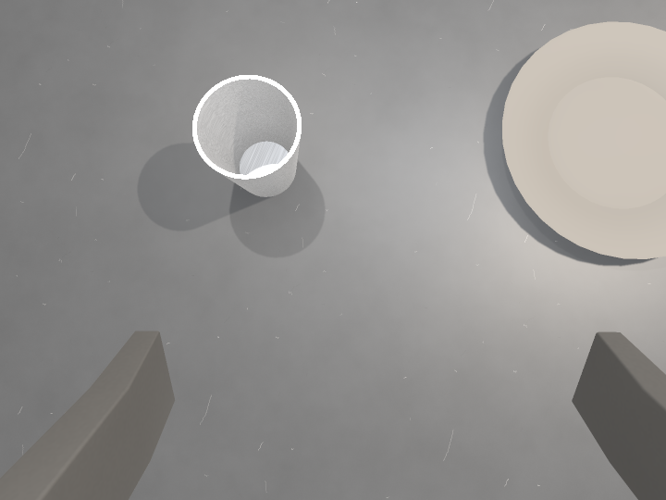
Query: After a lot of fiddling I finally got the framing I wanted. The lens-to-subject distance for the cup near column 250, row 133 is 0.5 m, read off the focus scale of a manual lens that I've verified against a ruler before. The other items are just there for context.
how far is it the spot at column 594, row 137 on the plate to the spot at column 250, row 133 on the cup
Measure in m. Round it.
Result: I get 0.4 m.
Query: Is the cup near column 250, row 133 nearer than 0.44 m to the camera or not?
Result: Nope.
